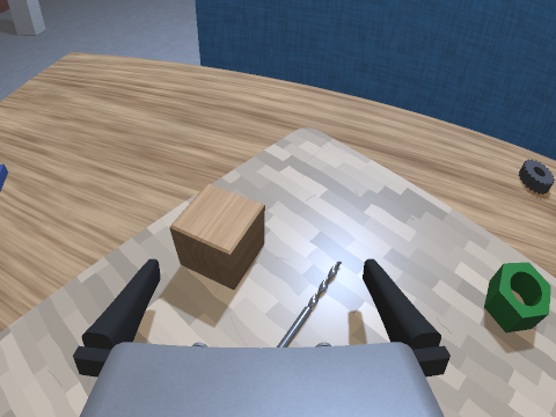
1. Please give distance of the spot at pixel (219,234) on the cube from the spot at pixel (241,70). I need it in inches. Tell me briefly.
23.5 in or so.
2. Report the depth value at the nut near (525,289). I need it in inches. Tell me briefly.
6.7 in, roughly.
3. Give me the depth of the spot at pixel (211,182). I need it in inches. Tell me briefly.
Roughly 8.9 in from the viewpoint.
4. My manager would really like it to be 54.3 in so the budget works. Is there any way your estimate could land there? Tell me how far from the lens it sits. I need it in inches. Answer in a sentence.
The camera is 8.9 in from the spot at pixel (211,182).
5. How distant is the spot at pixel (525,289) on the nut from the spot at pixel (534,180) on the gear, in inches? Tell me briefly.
Around 4 in, point to point.
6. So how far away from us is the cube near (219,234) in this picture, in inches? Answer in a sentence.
Its depth is about 6.2 in.
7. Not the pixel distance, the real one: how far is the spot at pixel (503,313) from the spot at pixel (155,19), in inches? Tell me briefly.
roughly 113 in
